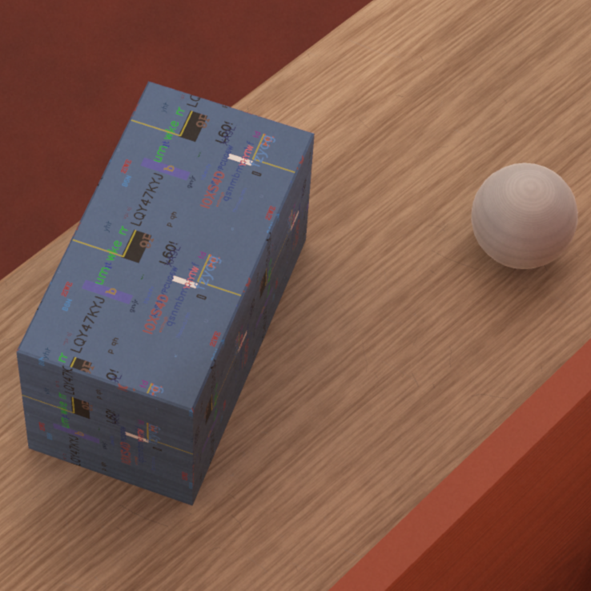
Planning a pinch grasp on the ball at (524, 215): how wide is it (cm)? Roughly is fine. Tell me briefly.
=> 4 centimetres or so.
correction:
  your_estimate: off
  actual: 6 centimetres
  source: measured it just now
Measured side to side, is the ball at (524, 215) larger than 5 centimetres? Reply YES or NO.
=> YES.
